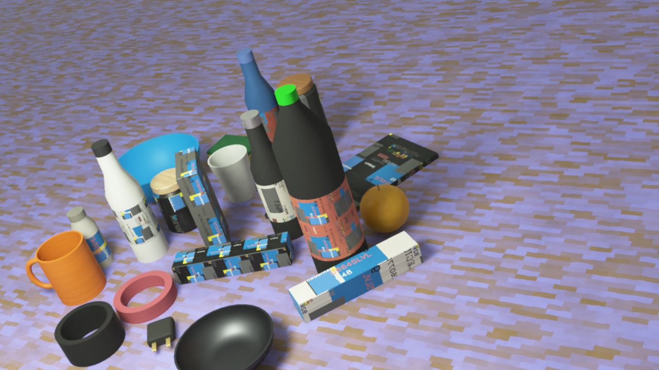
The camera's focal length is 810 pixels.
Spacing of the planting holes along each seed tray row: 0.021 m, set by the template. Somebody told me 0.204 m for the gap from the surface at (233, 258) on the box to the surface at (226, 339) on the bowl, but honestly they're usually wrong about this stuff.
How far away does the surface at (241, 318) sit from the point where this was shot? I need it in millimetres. About 1192 millimetres
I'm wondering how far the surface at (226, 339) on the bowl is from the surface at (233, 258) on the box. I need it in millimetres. About 157 millimetres
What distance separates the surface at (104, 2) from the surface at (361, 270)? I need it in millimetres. About 2028 millimetres
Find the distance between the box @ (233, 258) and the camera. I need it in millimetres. About 1300 millimetres
